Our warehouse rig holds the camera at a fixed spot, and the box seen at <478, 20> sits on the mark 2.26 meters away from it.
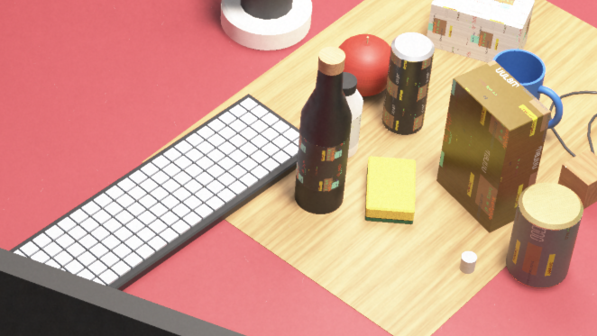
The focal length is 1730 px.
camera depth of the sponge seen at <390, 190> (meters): 2.09
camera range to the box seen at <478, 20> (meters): 2.26
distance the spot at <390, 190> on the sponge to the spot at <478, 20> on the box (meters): 0.3
